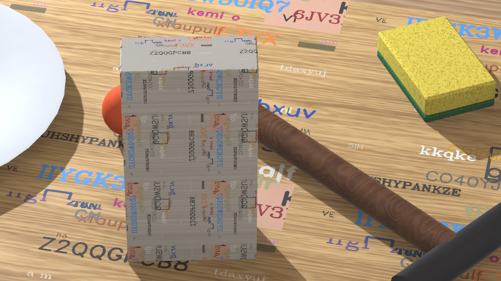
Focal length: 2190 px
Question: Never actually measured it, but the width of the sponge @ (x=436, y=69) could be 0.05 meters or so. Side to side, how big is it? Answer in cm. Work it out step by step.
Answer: Depth ≈ 170.5 cm
Edge pixels: (403, 92), (468, 45)
Span in the image = sqrt((468 - 403)^2 + (92 - 45)^2) = 80 px
Actual span = depth * span in the image / focal length = 170.5 * 80 / 2190 = 6.2 cm
